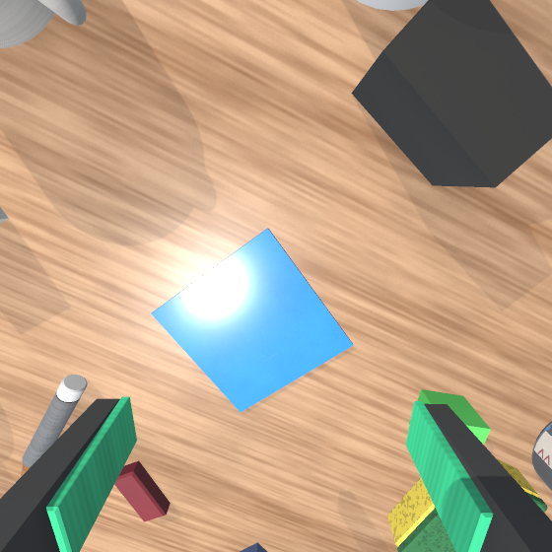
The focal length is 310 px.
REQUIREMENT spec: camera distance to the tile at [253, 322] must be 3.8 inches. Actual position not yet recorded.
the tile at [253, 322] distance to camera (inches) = 7.6
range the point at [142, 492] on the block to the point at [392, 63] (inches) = 11.7
